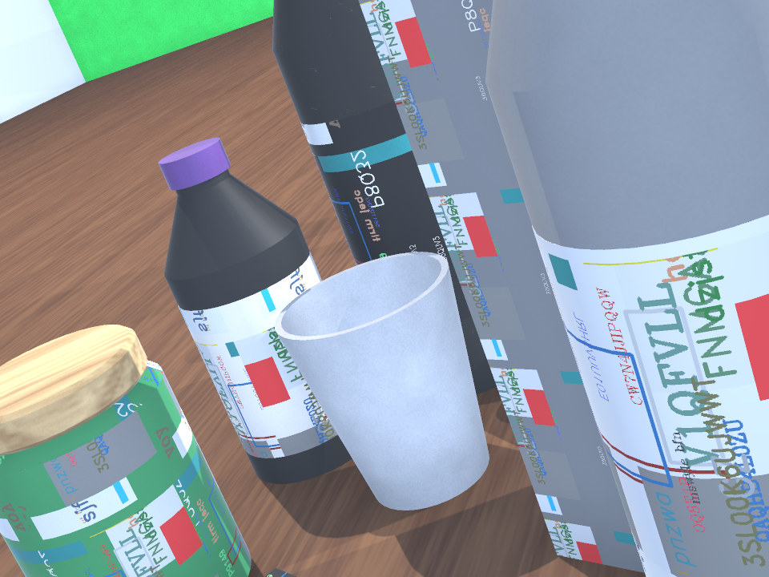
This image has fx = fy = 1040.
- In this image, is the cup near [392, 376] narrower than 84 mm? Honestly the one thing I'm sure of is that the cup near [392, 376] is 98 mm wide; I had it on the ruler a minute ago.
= no
